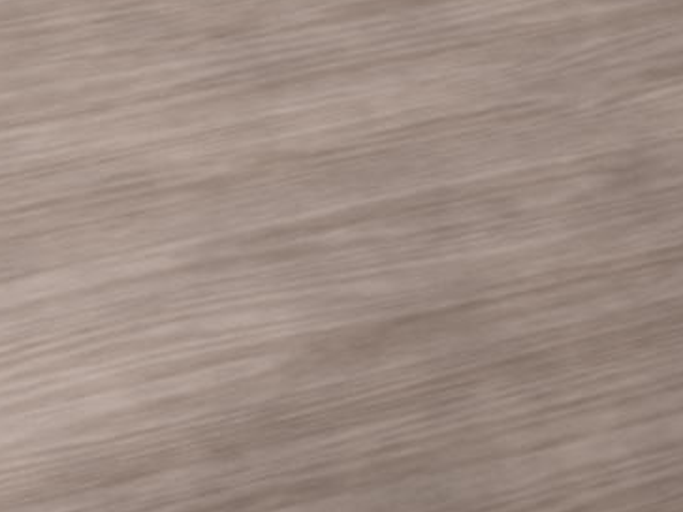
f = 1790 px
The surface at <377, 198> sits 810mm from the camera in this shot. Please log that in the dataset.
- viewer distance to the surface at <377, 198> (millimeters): 810
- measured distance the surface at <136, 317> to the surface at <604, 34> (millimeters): 319
